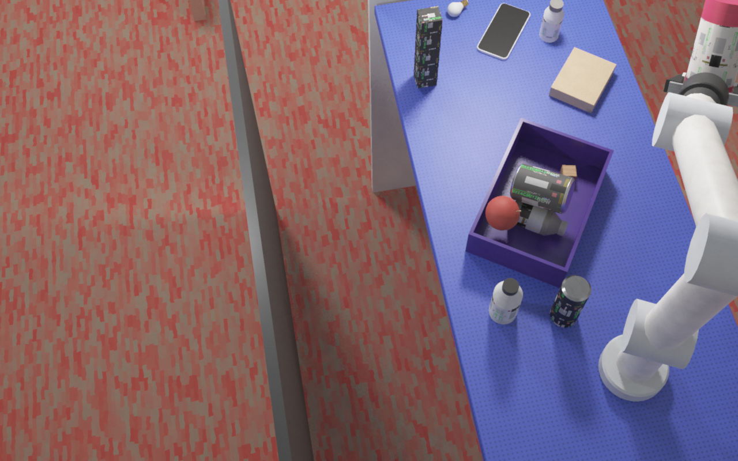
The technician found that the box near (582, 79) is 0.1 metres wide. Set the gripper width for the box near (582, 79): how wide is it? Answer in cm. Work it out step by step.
Physical size ≈ 10.0 cm (your figure)
There's nothing to calculate: the width is 10.0 cm.
